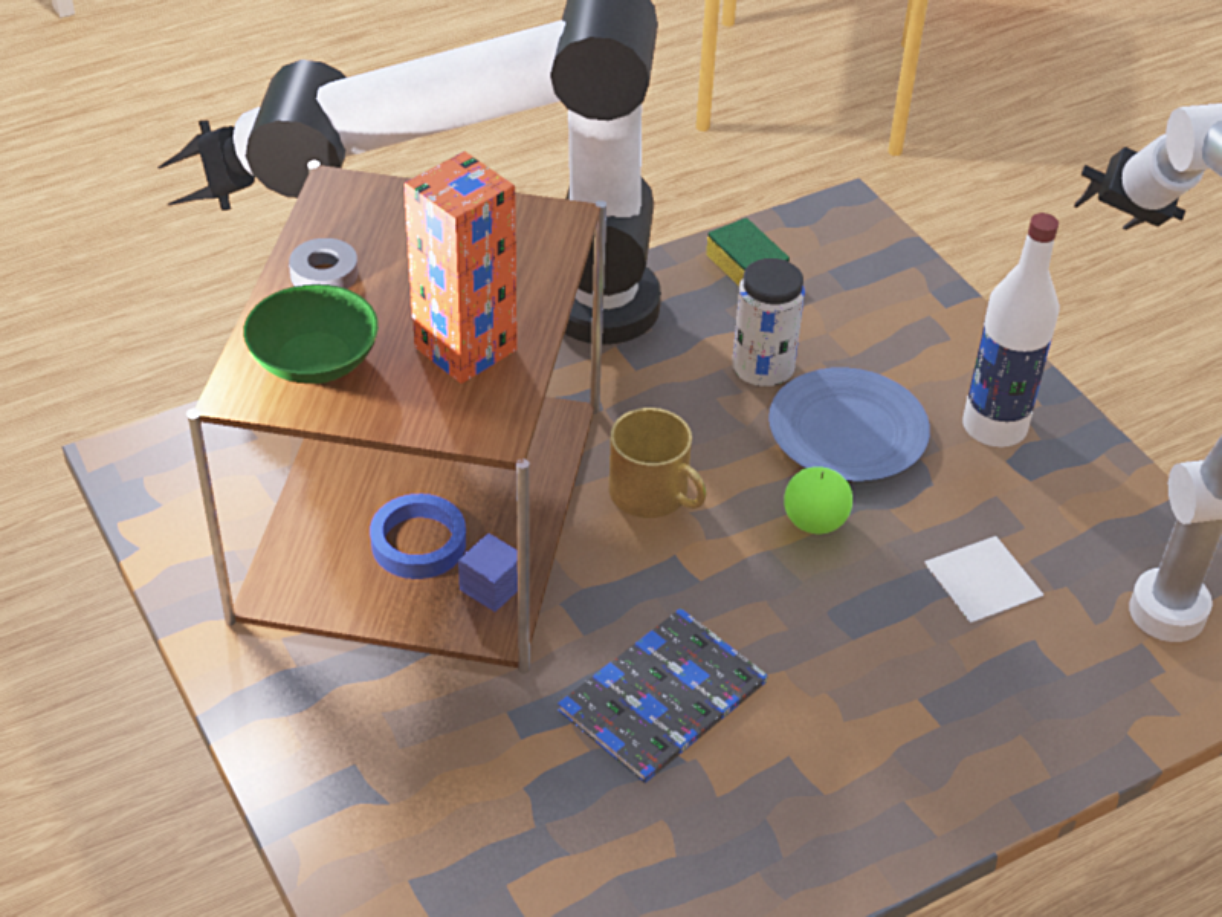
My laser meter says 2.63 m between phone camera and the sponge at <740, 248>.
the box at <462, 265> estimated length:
0.24 m
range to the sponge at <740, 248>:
2.63 m
